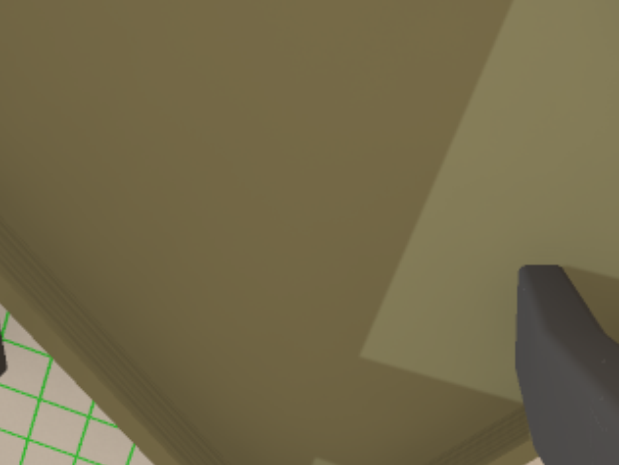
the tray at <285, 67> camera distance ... 11.3 centimetres
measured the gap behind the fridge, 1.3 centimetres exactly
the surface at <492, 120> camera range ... 11 centimetres
